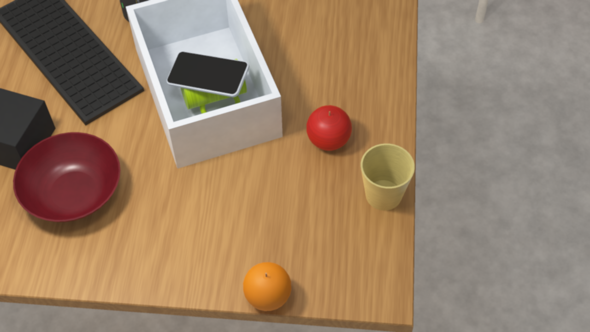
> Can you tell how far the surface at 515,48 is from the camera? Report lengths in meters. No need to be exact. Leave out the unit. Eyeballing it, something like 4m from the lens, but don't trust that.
2.8
